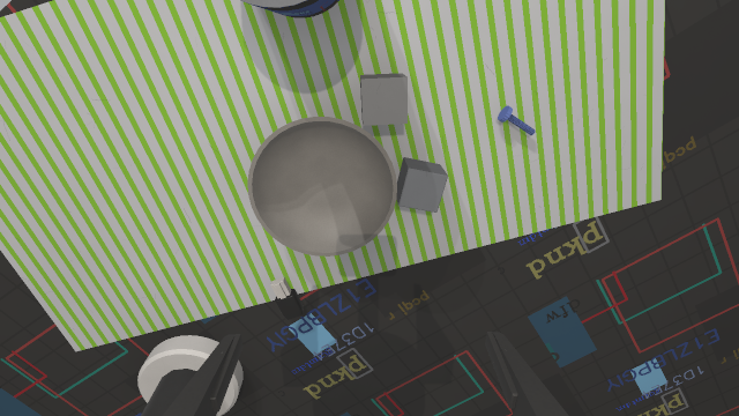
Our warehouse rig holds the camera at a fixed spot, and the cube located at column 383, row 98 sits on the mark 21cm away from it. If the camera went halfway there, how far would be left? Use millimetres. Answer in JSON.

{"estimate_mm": 105}

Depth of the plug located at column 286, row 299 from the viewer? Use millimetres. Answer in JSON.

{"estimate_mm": 274}

